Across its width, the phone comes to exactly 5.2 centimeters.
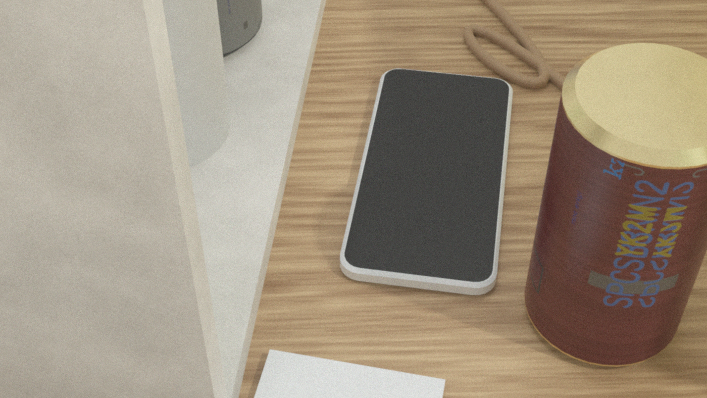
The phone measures 5.2 centimeters across.
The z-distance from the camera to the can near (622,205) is 26.5 centimeters.
